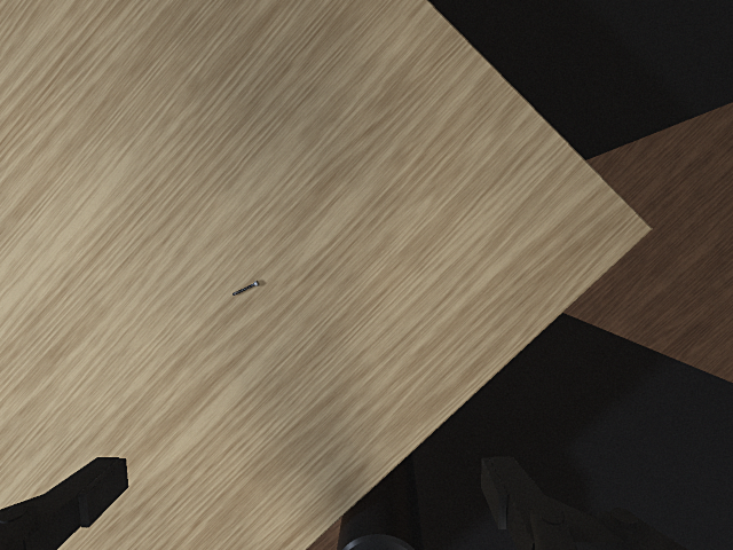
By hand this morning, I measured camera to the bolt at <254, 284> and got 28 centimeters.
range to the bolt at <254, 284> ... 28 centimeters
